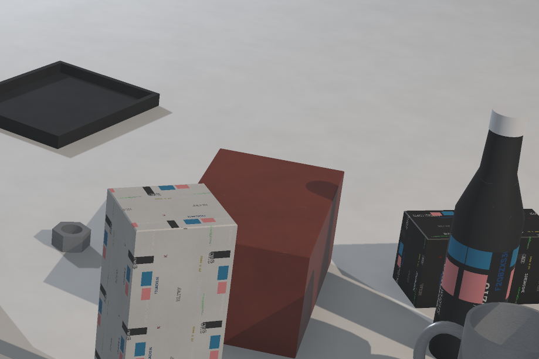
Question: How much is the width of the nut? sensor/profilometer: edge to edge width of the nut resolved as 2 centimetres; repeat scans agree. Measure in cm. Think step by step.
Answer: Physical size = 2.0 cm (as stated)
No estimate is needed, so the answer is 2.0 cm.
